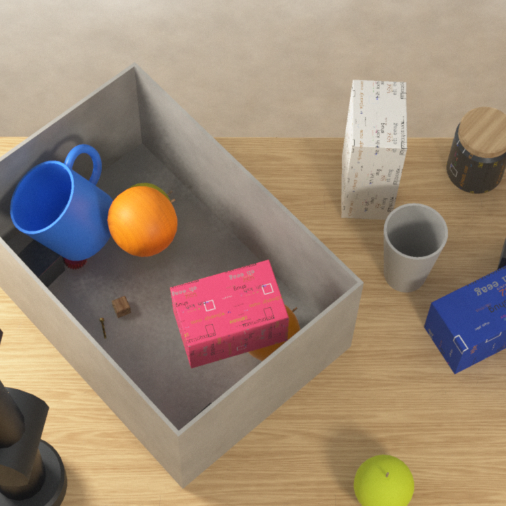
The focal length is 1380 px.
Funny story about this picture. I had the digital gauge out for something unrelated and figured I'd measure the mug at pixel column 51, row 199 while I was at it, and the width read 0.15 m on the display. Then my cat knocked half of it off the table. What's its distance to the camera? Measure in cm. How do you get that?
Actual size ≈ 15.0 cm (from the question)
Opposite edges: (21, 231), (104, 191)
Size in the image = √((104 − 21)² + (231 − 191)²) = 92 px
Distance = focal length × actual size / size in the image = 1380 × 15.0 / 92 = 225.0 cm
